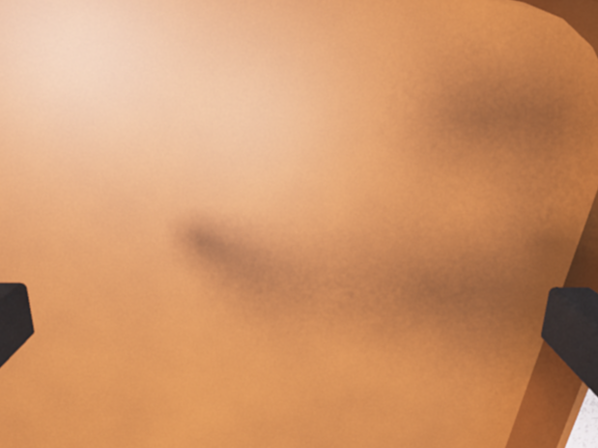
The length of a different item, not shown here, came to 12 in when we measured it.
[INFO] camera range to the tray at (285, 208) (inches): 6.6
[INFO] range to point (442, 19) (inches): 6
